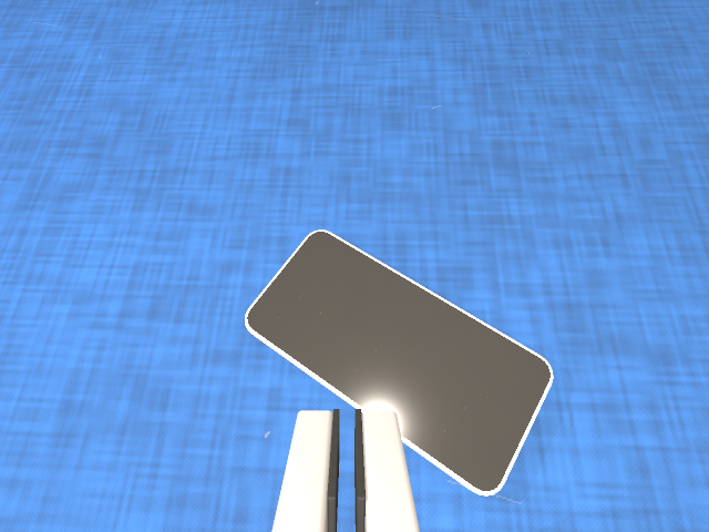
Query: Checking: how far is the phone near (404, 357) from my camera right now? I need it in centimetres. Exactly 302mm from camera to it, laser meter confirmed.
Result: 30.2 cm, going by the figure you gave.
